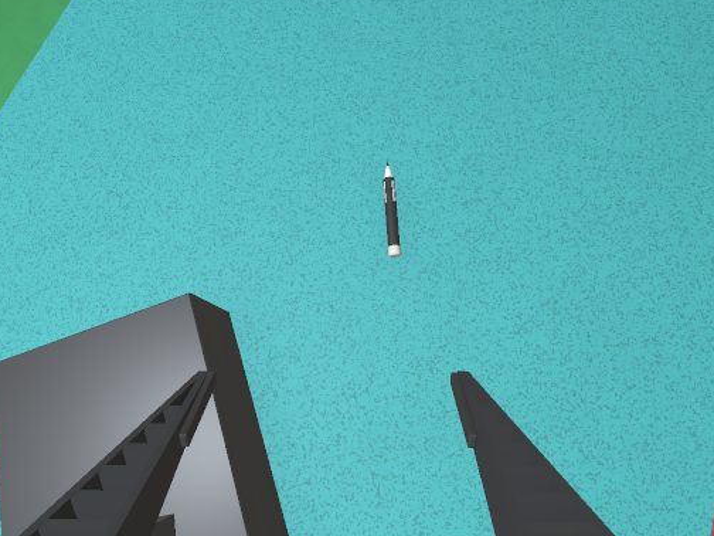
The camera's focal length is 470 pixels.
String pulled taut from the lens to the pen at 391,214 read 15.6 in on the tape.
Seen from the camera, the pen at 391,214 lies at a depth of 15.6 in.
